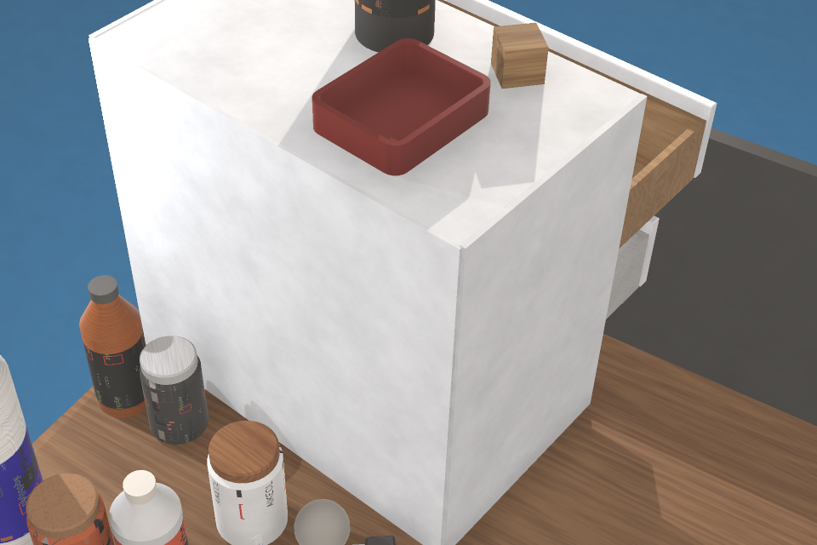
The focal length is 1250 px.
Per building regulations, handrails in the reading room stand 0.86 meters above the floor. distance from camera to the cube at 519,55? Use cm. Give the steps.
Actual size ≈ 5.3 cm
Opposite edges: (491, 58), (547, 52)
Apparent size = √((547 − 491)² + (58 − 52)²) = 56 px
Depth = focal length × actual size / apparent size = 1250 × 5.3 / 56 = 118.3 cm
